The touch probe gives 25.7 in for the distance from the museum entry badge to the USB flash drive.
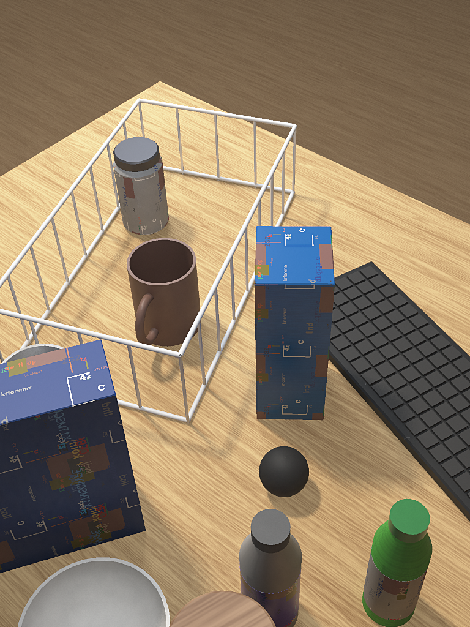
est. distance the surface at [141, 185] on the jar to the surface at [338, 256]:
10.4 in.
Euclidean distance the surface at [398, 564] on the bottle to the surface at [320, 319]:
9 in.
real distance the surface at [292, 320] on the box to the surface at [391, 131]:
81.1 in.
